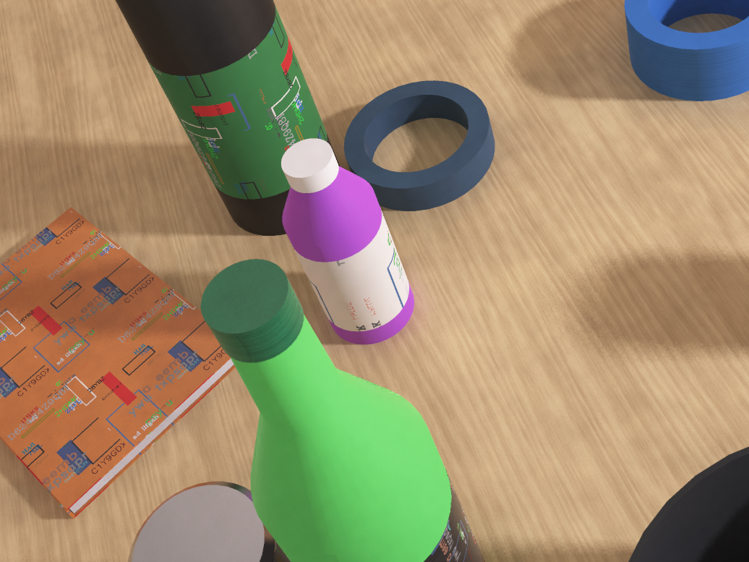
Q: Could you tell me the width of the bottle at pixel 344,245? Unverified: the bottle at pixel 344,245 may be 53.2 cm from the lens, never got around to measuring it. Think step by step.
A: Depth ≈ 66.5 cm
Opposite edges: (299, 258), (385, 223)
Size in the image = sqrt((385 - 299)^2 + (258 - 223)^2) = 93 px
Focal length ≈ 1130 px
True size = depth * size in the image / focal length = 66.5 * 93 / 1130 = 5.5 cm
